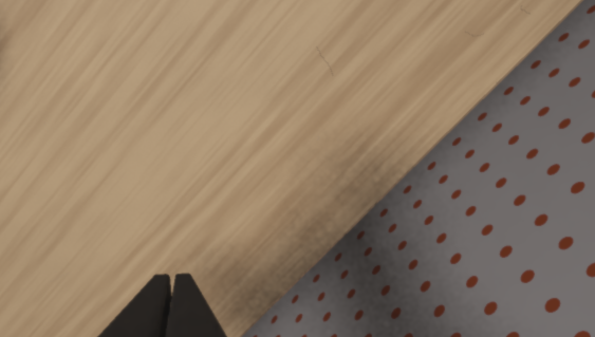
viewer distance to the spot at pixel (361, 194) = 29.1 centimeters
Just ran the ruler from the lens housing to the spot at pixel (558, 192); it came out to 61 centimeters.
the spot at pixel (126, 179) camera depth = 27.6 centimeters
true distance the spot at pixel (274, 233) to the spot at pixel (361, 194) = 4.6 centimeters
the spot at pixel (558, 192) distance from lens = 61 centimeters
